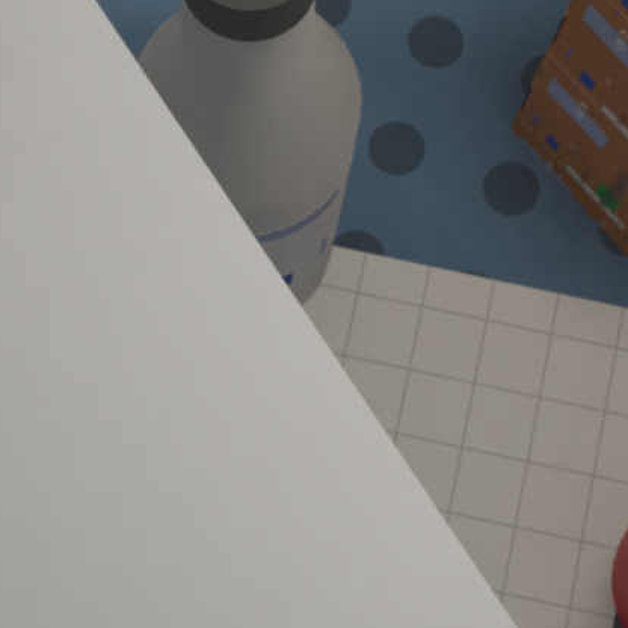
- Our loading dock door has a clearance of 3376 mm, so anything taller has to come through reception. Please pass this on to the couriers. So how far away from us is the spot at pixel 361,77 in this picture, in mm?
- 606 mm
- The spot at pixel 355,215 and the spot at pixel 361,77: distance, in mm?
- 49 mm
